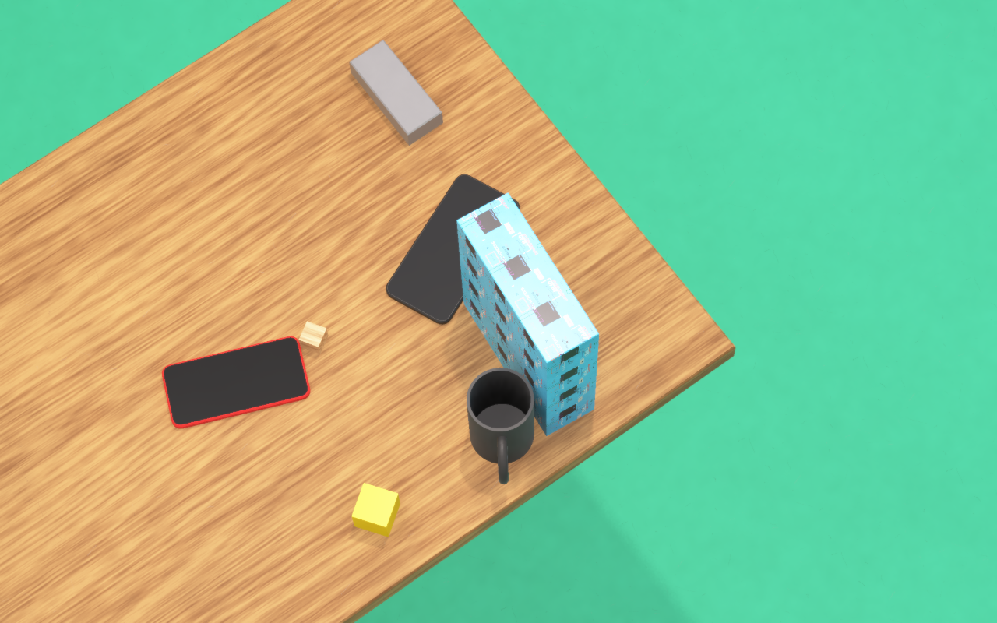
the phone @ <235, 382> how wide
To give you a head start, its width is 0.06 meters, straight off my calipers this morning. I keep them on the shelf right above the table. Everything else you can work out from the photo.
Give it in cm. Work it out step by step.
True size = 6.0 cm (as stated)
So the width is 6.0 cm.
